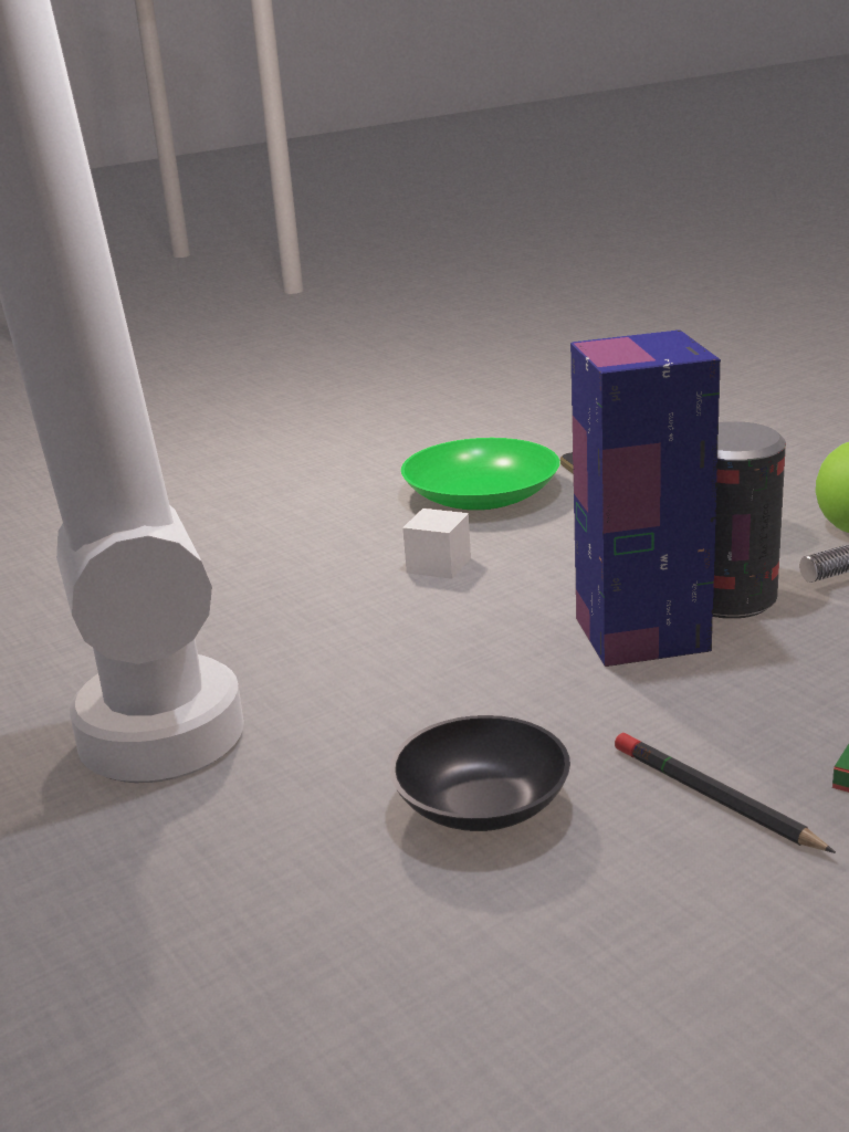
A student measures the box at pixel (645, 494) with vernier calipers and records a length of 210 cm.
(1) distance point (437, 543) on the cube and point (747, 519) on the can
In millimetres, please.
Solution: Roughly 233 millimeters in a straight line.
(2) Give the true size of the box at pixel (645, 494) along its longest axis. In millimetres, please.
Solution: It looks closer to 208 millimeters, so I'd double-check that 210 cm.
